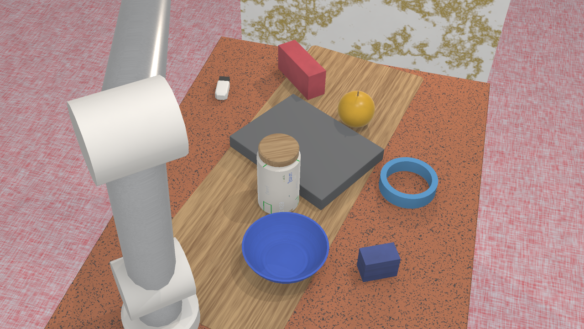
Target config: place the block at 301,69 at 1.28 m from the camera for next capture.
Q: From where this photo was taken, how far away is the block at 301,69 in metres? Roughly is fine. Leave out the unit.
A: 1.25
